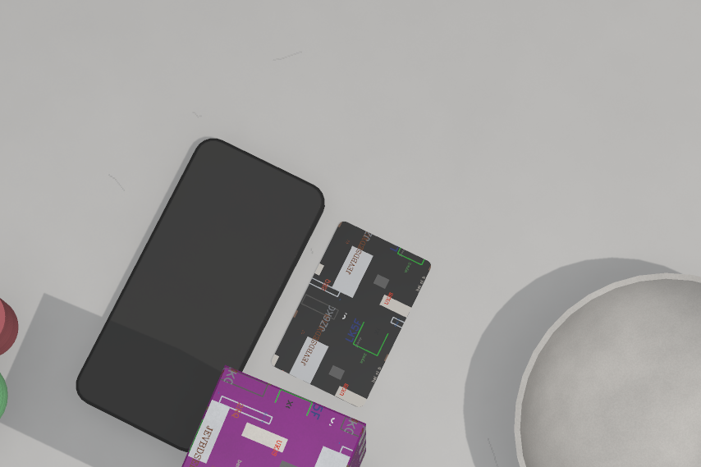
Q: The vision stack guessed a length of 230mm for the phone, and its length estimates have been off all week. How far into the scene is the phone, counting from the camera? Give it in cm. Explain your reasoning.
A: Physical span ≈ 15.6 cm
Endpoints: (132, 426), (269, 163)
Span in the image = √((269 − 132)² + (426 − 163)²) = 297 px
Focal length ≈ 2130 px
Depth = focal length × physical span / span in the image = 2130 × 15.6 / 297 = 111.9 cm
